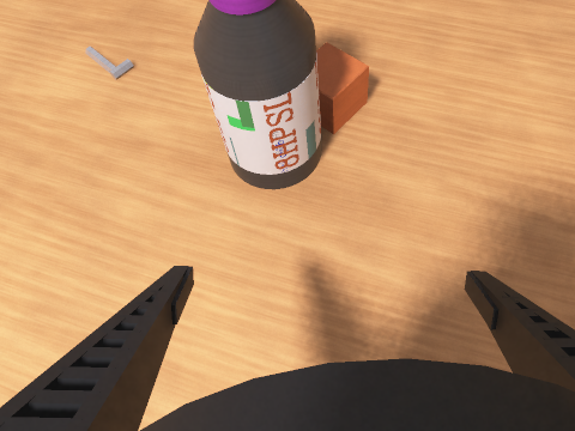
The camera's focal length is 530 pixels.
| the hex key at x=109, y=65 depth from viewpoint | 13.5 in |
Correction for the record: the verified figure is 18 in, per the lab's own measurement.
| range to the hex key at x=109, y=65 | 18 in |
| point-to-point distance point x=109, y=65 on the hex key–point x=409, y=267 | 12 in |
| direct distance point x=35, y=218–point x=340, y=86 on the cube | 9.7 in |
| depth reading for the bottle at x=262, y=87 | 11.7 in |
